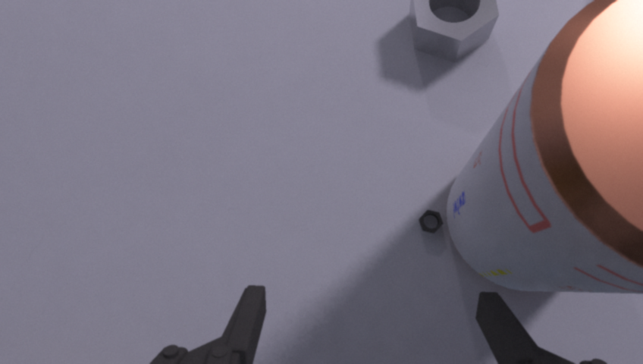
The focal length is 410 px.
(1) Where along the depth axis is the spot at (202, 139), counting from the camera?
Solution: 22.5 cm
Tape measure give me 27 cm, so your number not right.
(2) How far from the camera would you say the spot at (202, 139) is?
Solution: 27 cm
